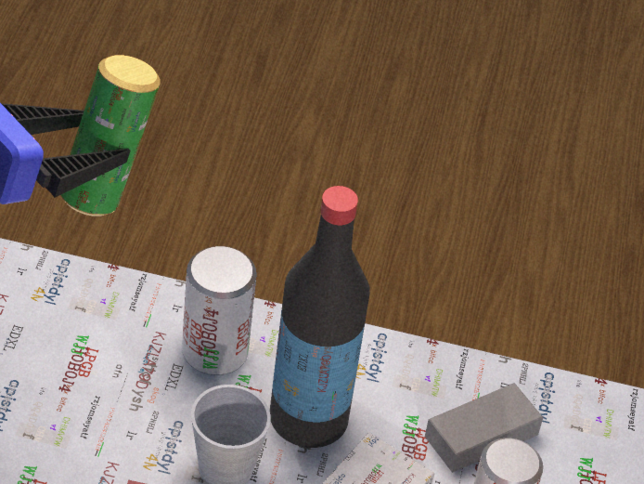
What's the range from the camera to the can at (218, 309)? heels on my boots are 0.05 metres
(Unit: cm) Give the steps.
Real span ≈ 6.4 cm
Endpoints: (184, 308), (251, 312)
Apparent span = √((251 − 184)² + (312 − 308)²) = 67 px
Focal length ≈ 1910 px
Depth = focal length × real span / apparent span = 1910 × 6.4 / 67 = 182.4 cm
